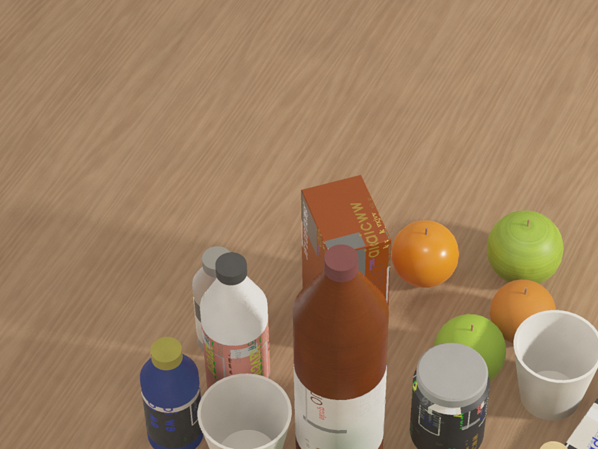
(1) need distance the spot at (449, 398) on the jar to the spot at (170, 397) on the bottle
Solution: The segment joining the spot at (449, 398) on the jar and the spot at (170, 397) on the bottle has a length of 0.27 m.
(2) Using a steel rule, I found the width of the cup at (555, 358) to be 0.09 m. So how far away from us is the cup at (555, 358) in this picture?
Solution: The scene depth at the cup at (555, 358) is 1.88 m.
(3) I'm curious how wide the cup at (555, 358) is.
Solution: In reality, the cup at (555, 358) is 0.09 m wide.
